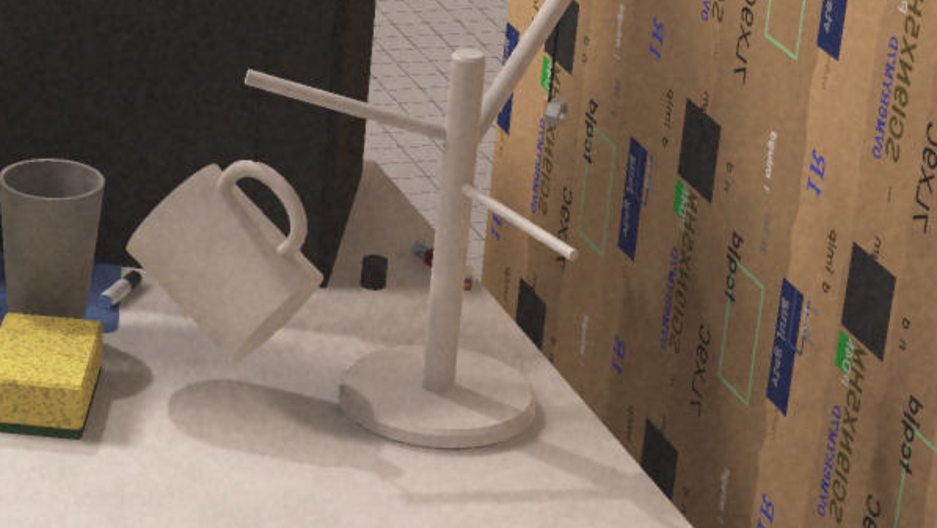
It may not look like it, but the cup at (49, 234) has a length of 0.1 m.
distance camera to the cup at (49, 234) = 1.86 m
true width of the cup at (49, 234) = 0.06 m
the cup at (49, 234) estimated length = 0.1 m
